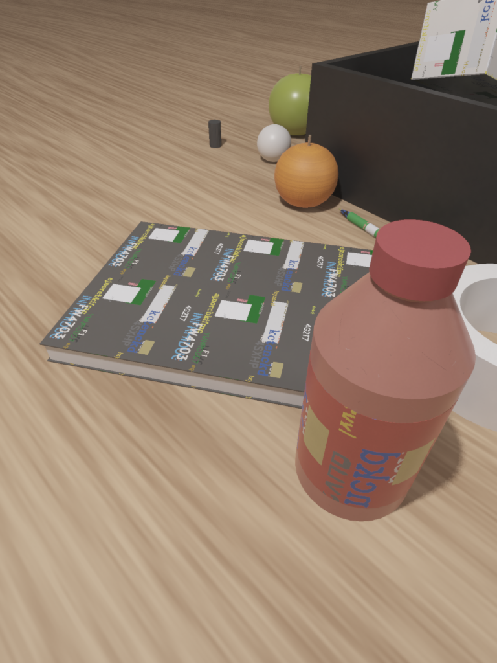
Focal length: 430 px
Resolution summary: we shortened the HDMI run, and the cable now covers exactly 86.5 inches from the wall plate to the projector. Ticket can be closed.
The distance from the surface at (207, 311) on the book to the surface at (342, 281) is 4.3 inches.
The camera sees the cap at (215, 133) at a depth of 22.5 inches.
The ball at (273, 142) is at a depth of 20.4 inches.
